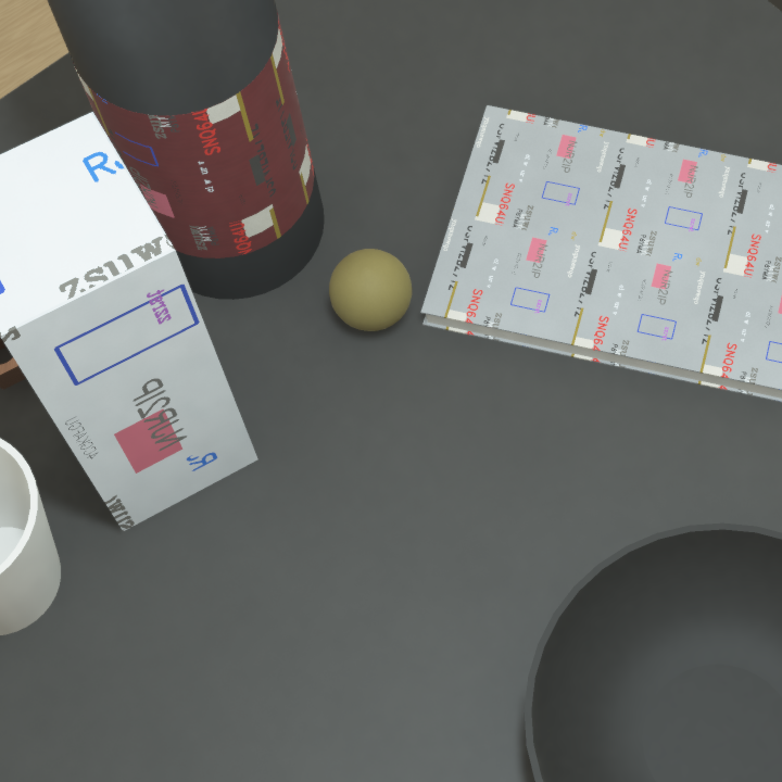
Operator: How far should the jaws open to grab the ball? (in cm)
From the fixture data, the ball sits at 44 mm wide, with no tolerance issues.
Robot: 4.4 cm
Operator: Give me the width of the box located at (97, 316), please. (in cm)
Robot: 8 cm
